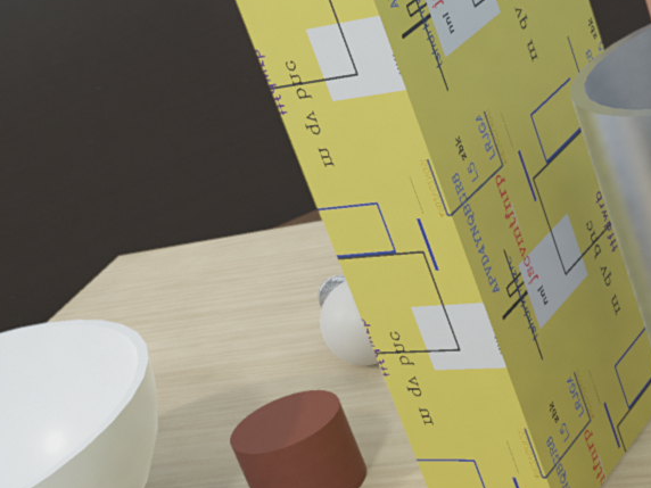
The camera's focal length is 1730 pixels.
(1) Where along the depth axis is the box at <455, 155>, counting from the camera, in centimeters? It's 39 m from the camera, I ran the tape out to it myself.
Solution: 39 m can't be right. It looks like about 38.6 centimeters.
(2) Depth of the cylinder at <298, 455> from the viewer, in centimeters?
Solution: 46 centimeters
